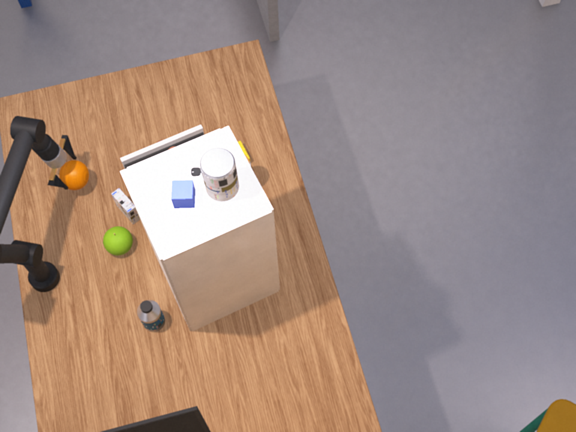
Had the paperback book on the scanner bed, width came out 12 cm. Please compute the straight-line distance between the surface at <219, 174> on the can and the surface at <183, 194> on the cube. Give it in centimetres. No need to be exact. 11 cm
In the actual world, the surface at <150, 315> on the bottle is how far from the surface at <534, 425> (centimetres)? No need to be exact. 121 cm
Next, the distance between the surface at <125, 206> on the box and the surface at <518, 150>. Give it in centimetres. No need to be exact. 163 cm
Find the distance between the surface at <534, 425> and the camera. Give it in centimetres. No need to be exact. 240 cm
